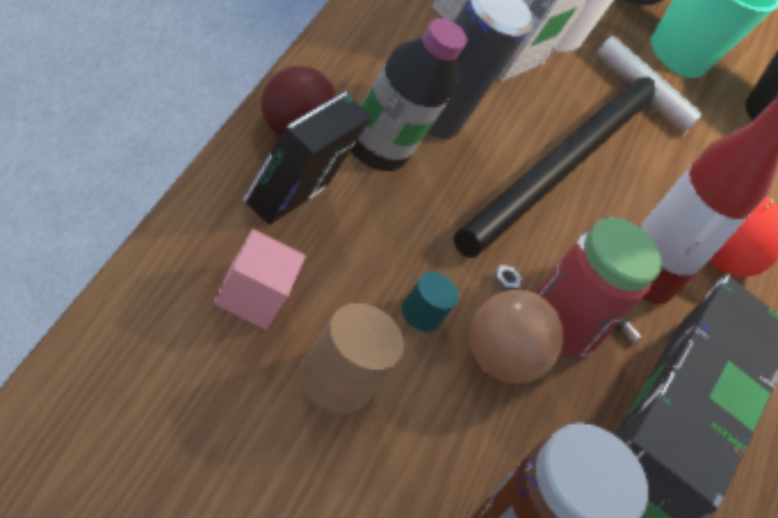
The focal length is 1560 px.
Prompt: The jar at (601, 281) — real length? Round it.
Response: 0.09 m

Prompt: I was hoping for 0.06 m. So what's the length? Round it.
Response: 0.09 m

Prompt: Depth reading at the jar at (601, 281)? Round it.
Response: 1.13 m

